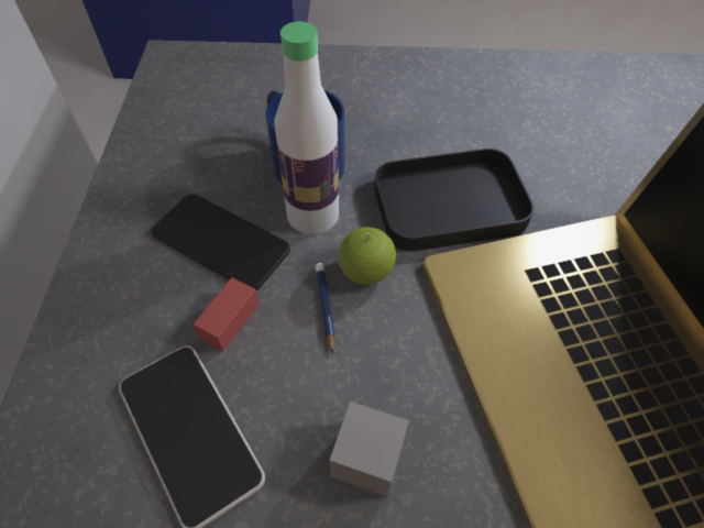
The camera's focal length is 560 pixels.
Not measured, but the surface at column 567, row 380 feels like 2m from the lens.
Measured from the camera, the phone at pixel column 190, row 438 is 0.493m away.
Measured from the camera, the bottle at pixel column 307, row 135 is 0.516m away.
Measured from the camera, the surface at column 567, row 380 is 0.522m away.
